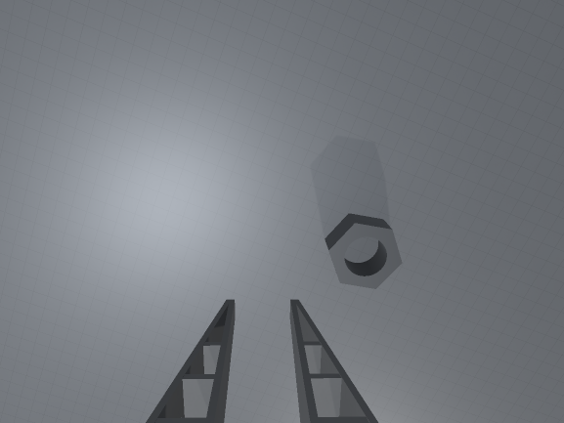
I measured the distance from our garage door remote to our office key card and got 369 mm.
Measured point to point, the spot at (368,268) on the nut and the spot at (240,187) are 93 mm apart.
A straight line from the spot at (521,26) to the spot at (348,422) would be 244 mm long.
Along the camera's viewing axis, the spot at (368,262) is 269 mm out.
